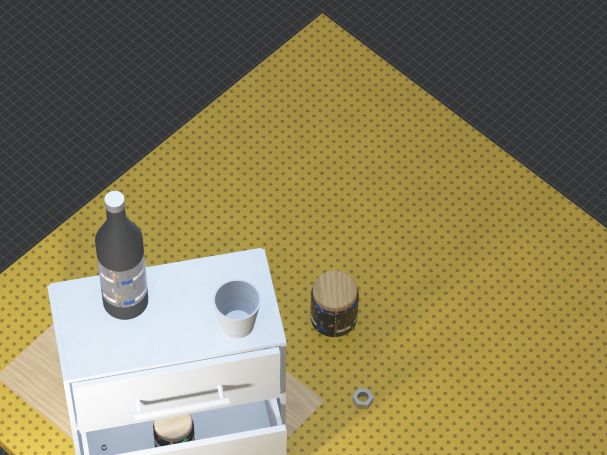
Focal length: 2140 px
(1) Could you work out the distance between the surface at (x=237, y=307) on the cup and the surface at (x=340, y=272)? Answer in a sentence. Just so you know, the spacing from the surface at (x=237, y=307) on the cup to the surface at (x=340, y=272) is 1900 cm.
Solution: That 1900 cm doesn't fit this picture. I'd estimate 38 cm.
